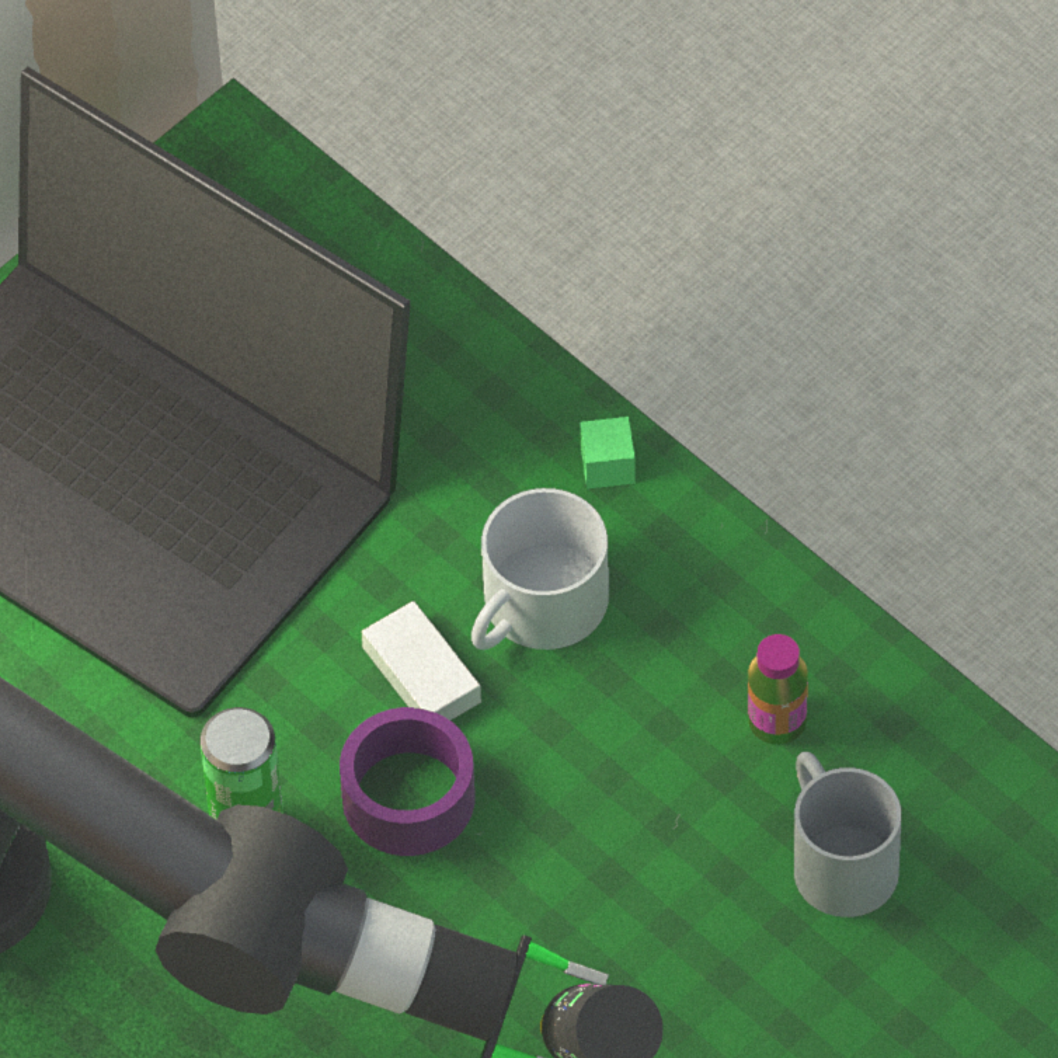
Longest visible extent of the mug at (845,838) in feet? 0.3 feet
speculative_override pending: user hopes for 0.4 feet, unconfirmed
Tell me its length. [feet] 0.3 feet
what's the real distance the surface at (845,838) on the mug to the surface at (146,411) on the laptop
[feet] 2.1 feet
